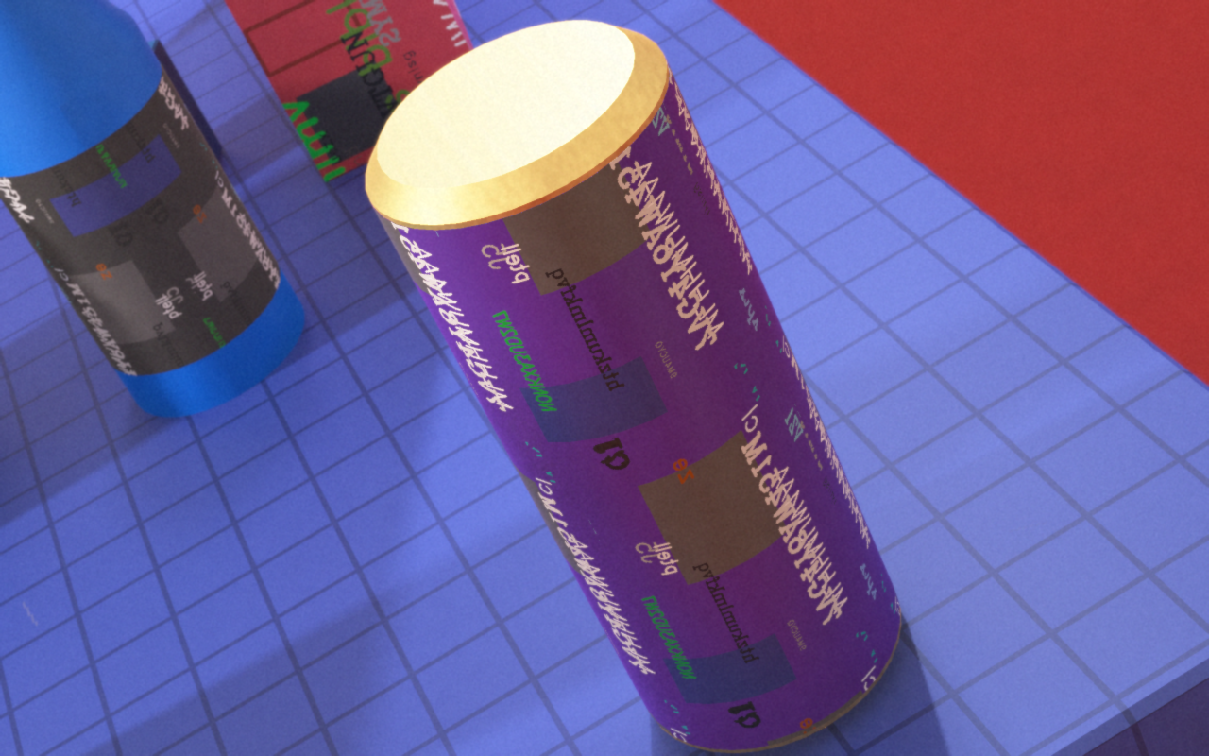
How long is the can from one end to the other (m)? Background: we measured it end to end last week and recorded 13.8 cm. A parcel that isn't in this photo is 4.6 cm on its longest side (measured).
0.138 metres
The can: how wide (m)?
0.052 metres
